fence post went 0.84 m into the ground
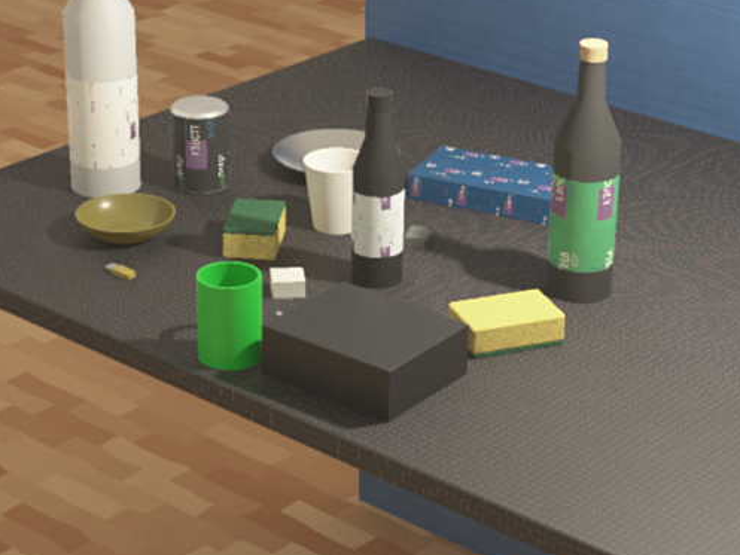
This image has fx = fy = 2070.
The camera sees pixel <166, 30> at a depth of 5.94 m.
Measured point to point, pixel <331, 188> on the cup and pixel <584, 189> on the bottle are 0.35 m apart.
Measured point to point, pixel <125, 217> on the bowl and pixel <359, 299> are 0.45 m apart.
